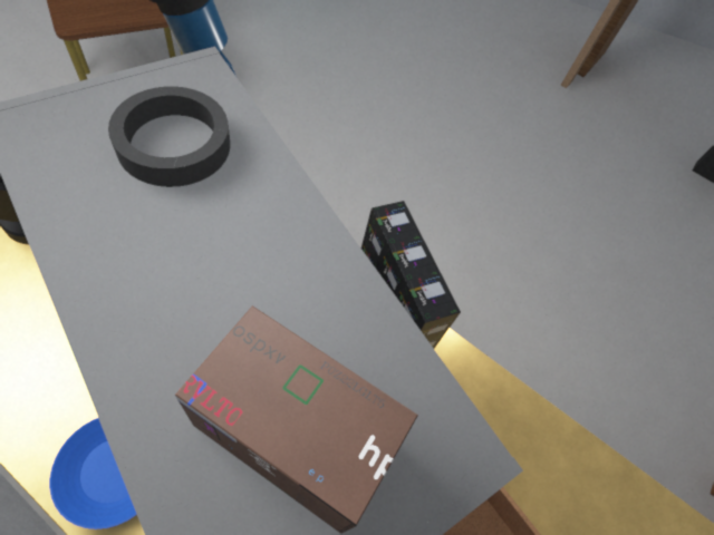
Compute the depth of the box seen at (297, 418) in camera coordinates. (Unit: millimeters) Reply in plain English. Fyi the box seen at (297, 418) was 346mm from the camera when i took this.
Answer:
Based on your figure, 346mm.
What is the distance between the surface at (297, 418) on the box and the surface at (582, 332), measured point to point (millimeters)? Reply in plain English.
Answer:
I get 2317mm.
